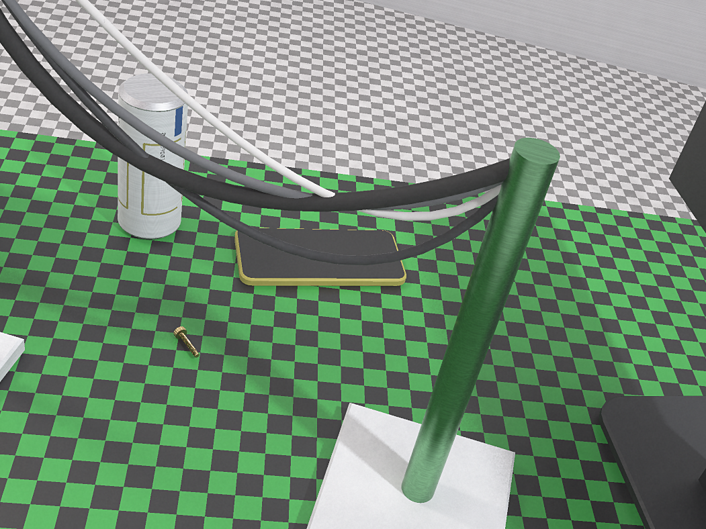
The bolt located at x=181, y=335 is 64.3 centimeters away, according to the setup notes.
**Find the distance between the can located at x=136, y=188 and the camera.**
The camera is 68.8 centimeters from the can located at x=136, y=188.

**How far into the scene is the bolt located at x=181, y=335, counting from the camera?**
The answer is 64.3 centimeters.

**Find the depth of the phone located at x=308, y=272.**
It's 71.4 centimeters away.

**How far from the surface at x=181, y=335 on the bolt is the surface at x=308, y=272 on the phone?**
11.9 centimeters

